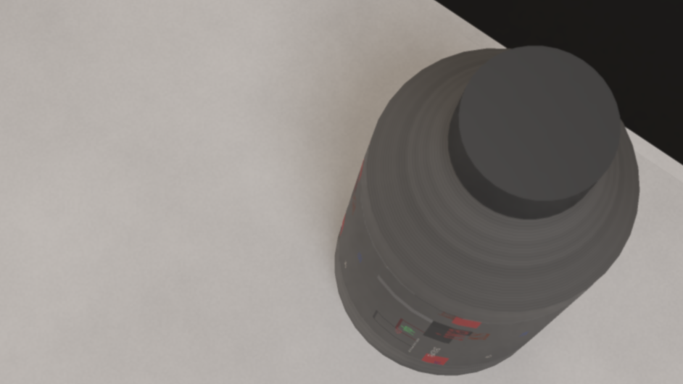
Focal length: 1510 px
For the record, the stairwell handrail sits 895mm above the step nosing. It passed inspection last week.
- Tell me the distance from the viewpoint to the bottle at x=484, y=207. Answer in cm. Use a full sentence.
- The bottle at x=484, y=207 sits 28.9 cm from the camera.
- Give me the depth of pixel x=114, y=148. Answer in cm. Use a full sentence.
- In camera coordinates, pixel x=114, y=148 has a depth of 39 cm.
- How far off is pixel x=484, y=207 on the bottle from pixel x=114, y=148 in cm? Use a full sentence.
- Measured point to point, pixel x=484, y=207 on the bottle and pixel x=114, y=148 are 13.3 cm apart.
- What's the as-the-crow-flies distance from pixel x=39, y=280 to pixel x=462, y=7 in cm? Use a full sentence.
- The straight-line distance between pixel x=39, y=280 and pixel x=462, y=7 is 113.6 cm.
